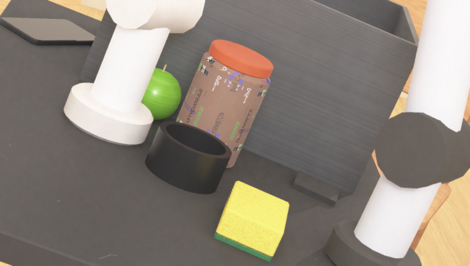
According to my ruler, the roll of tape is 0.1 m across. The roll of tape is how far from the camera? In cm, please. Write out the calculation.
Actual size = 10.0 cm (given)
Opposite edges: (152, 142), (223, 173)
Apparent size = sqrt((223 - 152)^2 + (173 - 142)^2) = 77 px
Focal length: about 1200 px
Depth = focal length * actual size / apparent size = 1200 * 10.0 / 77 = 155.8 cm
